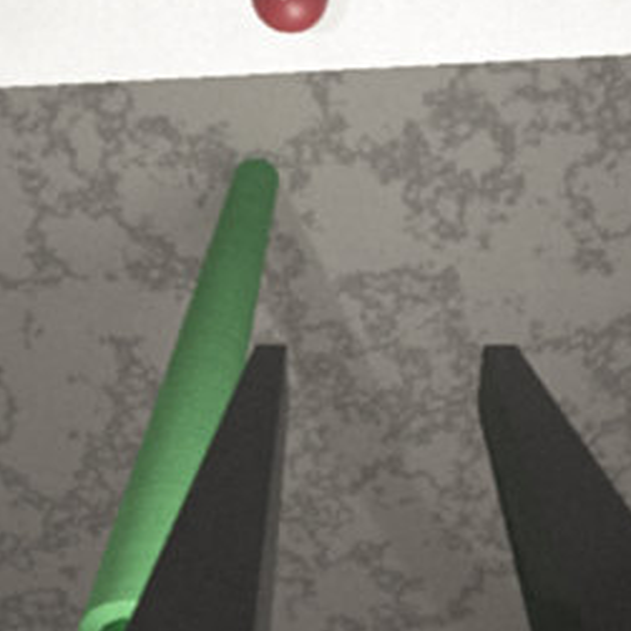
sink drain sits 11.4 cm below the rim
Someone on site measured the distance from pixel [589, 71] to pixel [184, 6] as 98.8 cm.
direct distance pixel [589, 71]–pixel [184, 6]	98.8 cm
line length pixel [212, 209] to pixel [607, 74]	74 cm
